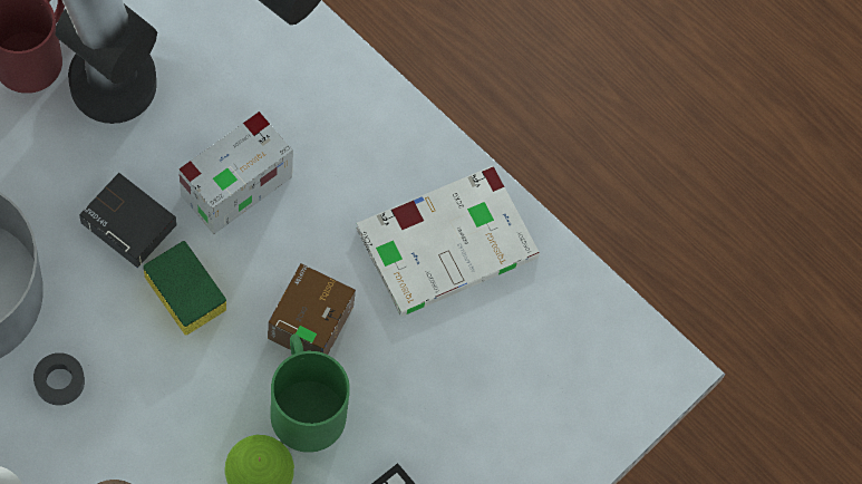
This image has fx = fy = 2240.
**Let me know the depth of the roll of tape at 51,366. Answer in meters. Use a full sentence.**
The depth of the roll of tape at 51,366 is 2.67 metres.

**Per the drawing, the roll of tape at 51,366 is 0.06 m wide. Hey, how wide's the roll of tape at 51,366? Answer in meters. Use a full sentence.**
Measured across, the roll of tape at 51,366 comes to 0.06 metres.

